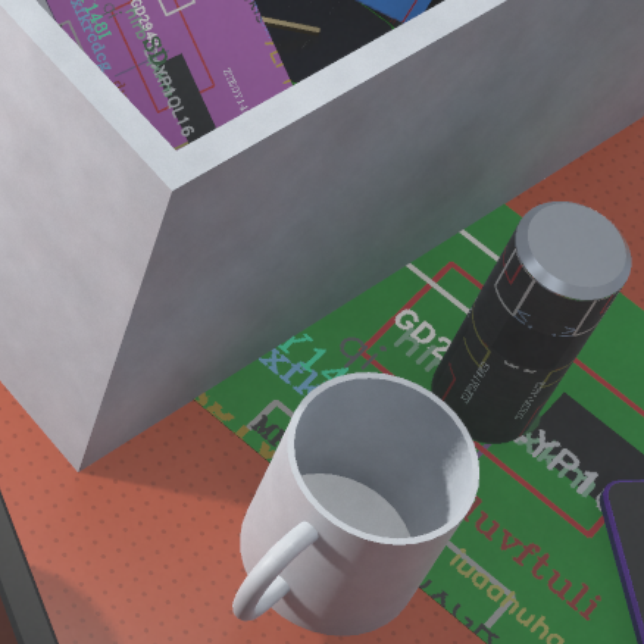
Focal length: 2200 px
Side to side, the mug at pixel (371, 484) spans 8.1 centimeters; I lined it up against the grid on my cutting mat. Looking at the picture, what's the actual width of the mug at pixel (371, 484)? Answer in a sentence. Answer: Measured across, the mug at pixel (371, 484) comes to 8.1 centimeters.
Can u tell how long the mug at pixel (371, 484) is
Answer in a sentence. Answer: Along its longest axis, the mug at pixel (371, 484) measures 12.1 centimeters.
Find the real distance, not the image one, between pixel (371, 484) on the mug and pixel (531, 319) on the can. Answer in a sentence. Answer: Pixel (371, 484) on the mug and pixel (531, 319) on the can are 11.4 centimeters apart.
